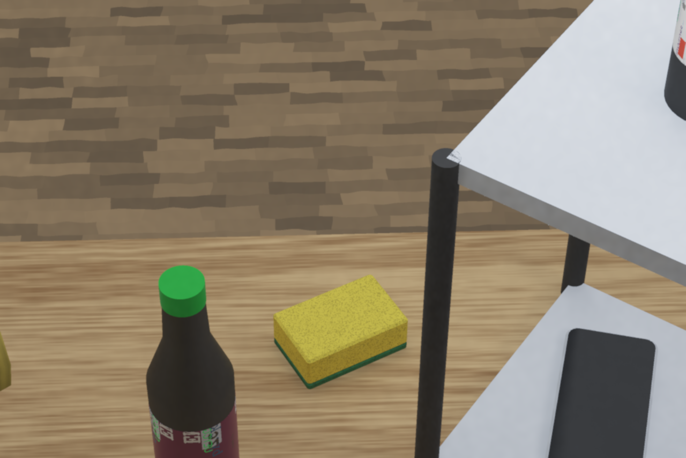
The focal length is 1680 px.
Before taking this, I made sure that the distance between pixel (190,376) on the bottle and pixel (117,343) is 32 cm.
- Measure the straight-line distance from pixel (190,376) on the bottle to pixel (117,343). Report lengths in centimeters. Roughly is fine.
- 32 cm
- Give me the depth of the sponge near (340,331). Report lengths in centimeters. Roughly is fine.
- Around 169 cm
